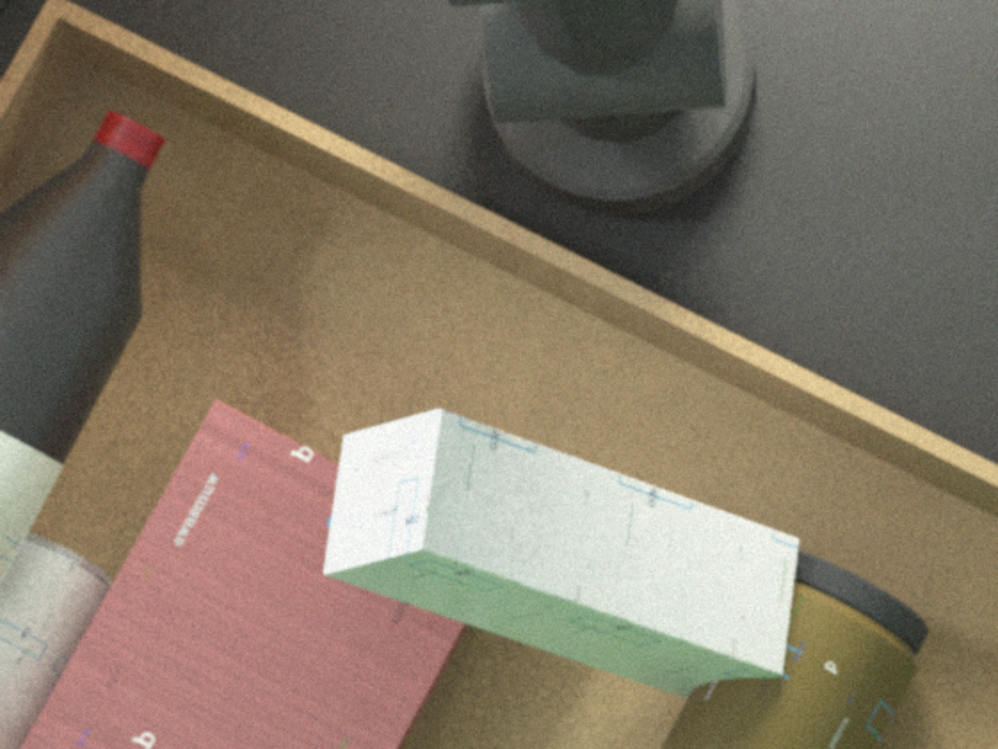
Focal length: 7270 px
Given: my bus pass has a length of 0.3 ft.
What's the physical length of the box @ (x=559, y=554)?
Around 0.7 ft
